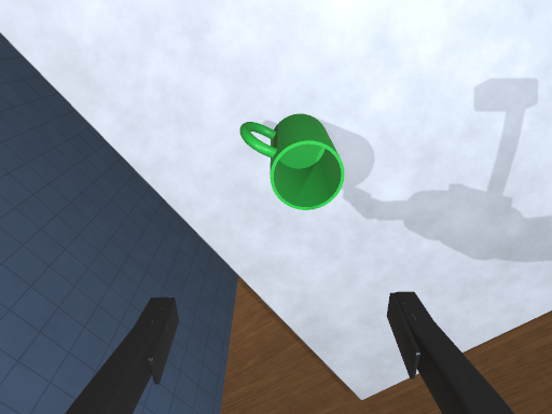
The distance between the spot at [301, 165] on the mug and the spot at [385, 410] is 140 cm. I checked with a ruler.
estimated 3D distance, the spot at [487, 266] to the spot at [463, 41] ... 24 cm.
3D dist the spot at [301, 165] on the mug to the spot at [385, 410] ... 140 cm.
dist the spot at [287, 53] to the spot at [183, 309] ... 60 cm.
